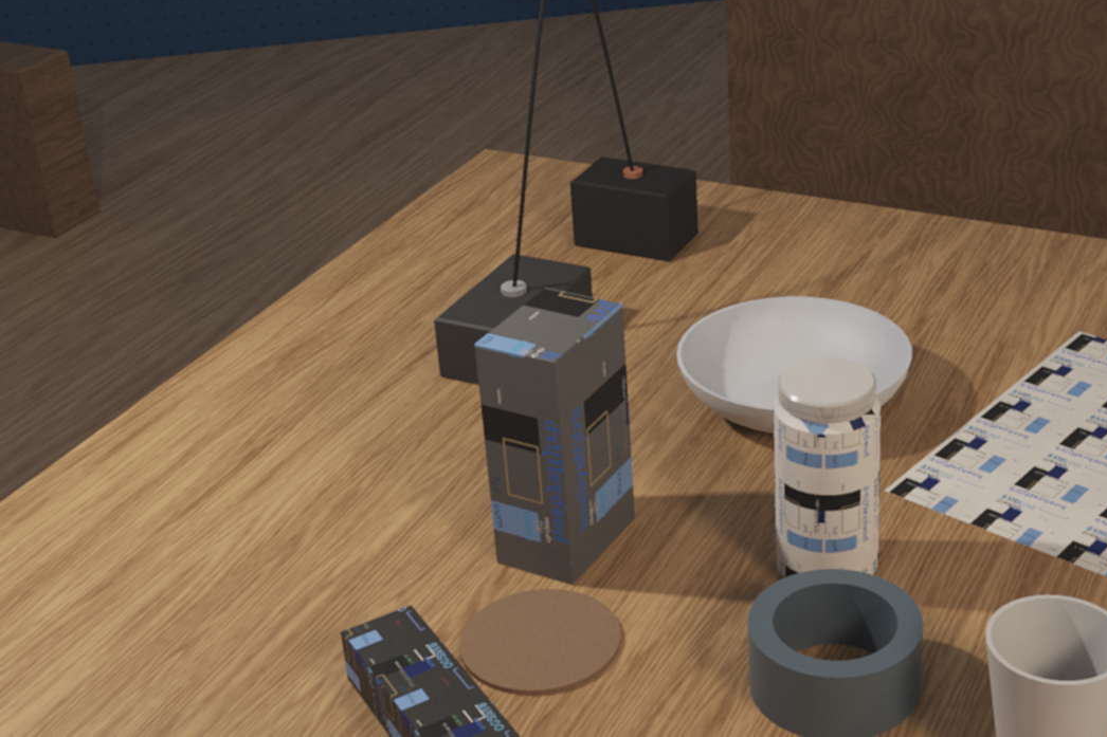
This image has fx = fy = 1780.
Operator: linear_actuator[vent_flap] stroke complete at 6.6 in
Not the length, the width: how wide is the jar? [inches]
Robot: Roughly 2.6 in
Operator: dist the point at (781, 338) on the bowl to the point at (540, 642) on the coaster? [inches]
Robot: Roughly 16 in
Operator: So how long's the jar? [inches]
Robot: Roughly 5.5 in
